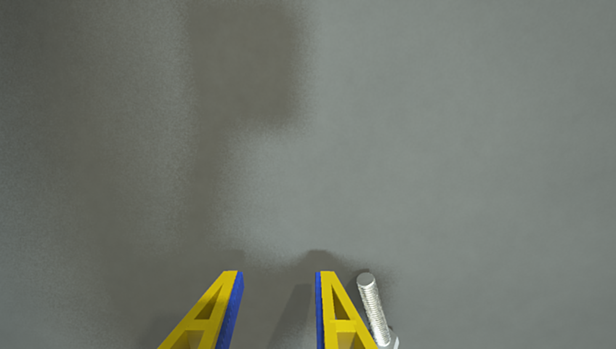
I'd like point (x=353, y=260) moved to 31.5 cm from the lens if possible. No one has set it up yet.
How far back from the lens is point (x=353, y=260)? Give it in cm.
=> 12.4 cm
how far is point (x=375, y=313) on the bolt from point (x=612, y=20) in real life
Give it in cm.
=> 12.7 cm
